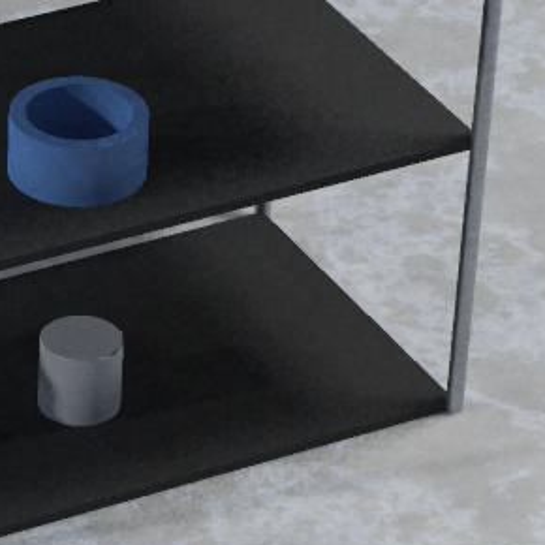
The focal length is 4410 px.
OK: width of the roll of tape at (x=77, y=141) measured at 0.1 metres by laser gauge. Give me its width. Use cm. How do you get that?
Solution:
Real size = 10.0 cm (from the question)
There's nothing to calculate: the width is 10.0 cm.
